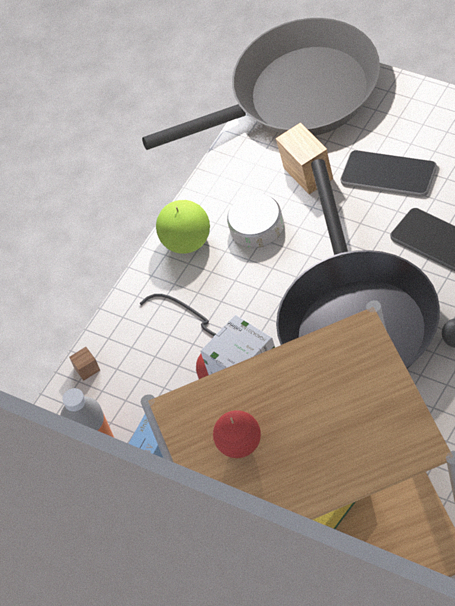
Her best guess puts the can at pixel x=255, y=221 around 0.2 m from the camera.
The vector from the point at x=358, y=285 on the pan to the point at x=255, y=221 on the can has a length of 0.19 m.
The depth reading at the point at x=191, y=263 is 3.07 m.
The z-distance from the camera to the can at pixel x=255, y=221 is 3.05 m.
